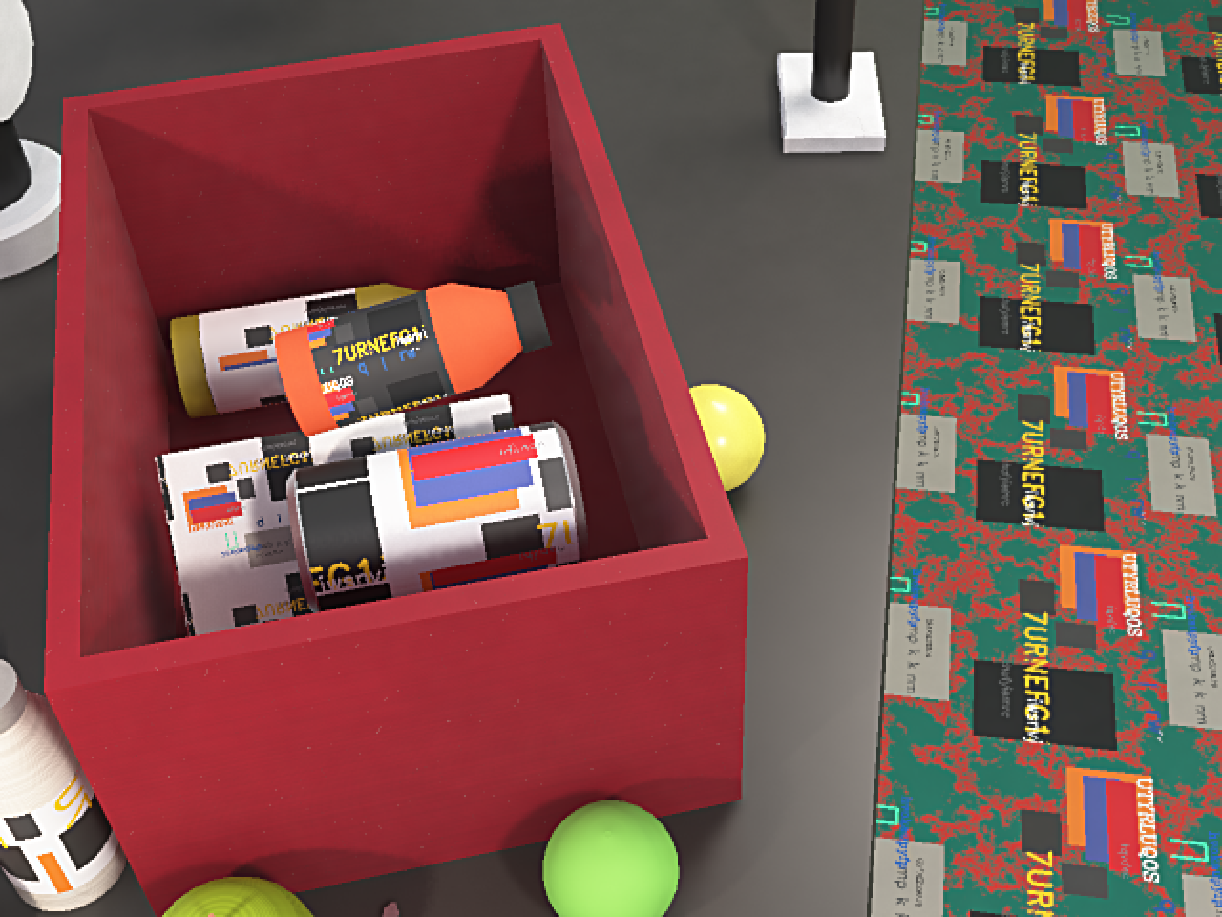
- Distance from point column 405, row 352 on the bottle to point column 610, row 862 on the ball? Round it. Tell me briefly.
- Looks like 23 centimetres.
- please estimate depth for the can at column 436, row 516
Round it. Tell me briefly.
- The depth is 69 centimetres.
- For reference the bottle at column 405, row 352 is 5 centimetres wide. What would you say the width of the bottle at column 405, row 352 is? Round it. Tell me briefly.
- It's 5 centimetres, as stated.
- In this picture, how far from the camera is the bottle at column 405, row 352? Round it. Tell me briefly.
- The camera is 76 centimetres from the bottle at column 405, row 352.
